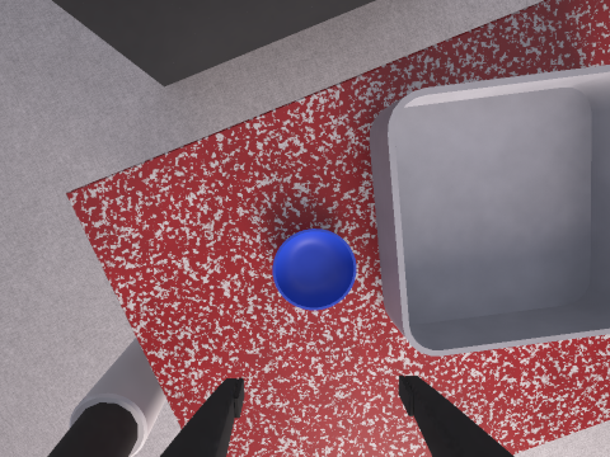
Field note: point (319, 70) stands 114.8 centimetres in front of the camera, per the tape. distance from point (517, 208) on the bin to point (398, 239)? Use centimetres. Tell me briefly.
Straight line: 16.9 centimetres.
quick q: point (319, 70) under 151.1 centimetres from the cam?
yes
